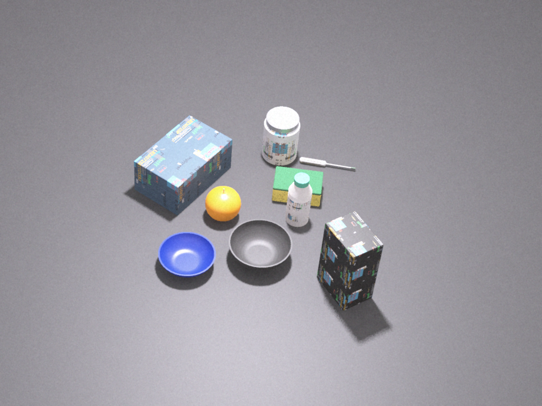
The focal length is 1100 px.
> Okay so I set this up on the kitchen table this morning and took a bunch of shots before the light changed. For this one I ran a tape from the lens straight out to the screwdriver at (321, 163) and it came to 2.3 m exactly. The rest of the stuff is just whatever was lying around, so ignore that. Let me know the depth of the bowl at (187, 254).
2.12 m
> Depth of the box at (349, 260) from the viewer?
1.96 m
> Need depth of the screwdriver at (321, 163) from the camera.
2.3 m
